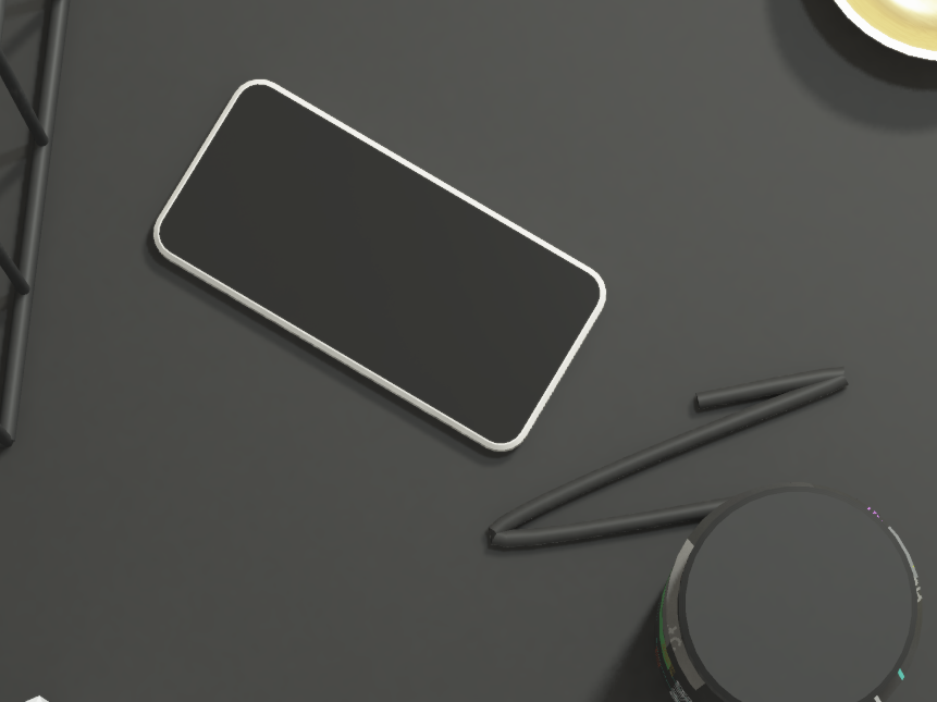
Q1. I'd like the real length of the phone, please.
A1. 0.15 m

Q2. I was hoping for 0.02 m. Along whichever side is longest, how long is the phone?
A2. 0.15 m

